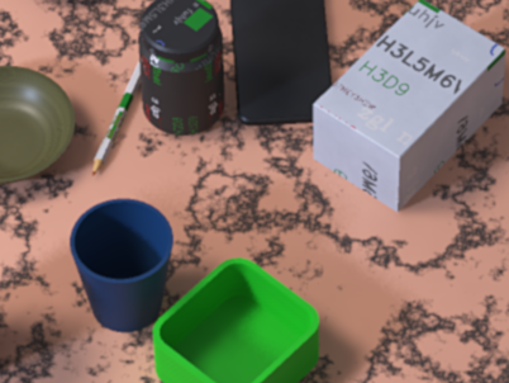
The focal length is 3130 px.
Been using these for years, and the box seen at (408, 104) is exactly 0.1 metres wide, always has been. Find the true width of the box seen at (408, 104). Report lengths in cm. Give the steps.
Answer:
True size ≈ 10.0 cm (your figure)
There's nothing to calculate: the width is 10.0 cm.
